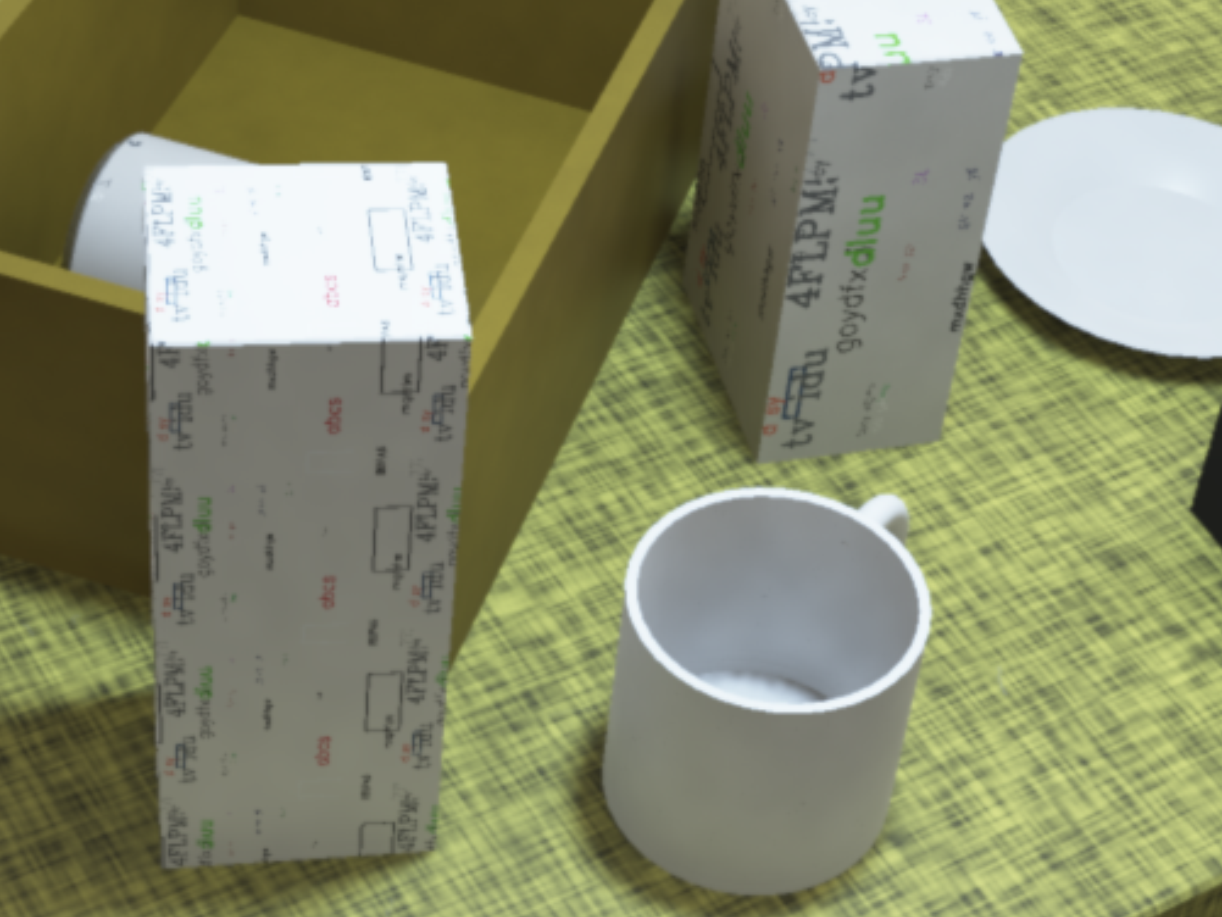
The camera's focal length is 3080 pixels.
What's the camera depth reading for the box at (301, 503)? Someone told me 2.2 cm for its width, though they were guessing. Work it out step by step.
Physical size: about 7.8 cm
Endpoints: (152, 517), (457, 509)
Apparent size = sqrt((457 - 152)^2 + (517 - 509)^2) = 305 px
Distance = focal length * physical size / apparent size = 3080 * 7.8 / 305 = 78.8 cm
